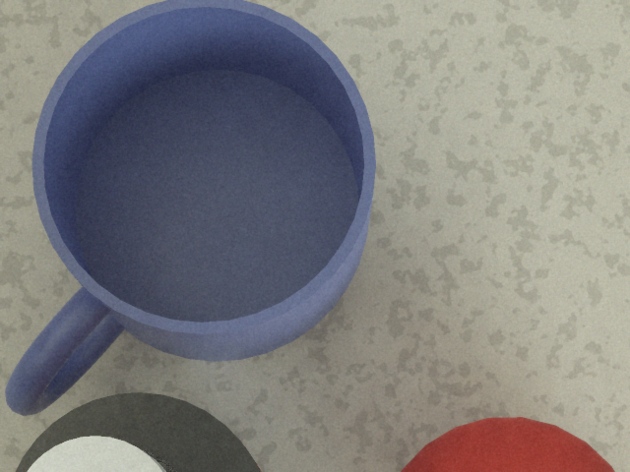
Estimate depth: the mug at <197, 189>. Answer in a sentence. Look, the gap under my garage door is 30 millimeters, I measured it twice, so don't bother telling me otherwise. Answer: The mug at <197, 189> is at a depth of 634 millimeters.
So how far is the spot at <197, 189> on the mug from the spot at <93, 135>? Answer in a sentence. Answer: Measured in 3D, the distance from the spot at <197, 189> on the mug to the spot at <93, 135> is 34 millimeters.
